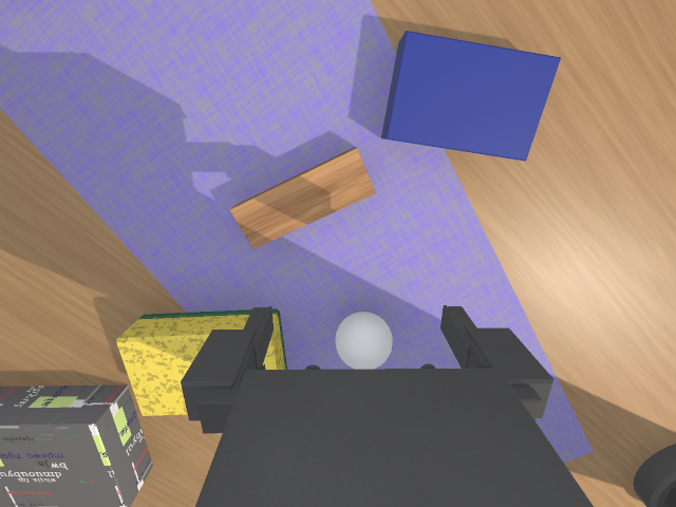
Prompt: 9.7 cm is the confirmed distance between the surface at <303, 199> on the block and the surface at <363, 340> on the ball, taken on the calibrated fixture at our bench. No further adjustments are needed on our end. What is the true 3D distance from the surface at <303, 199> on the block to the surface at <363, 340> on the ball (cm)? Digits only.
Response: 9.7

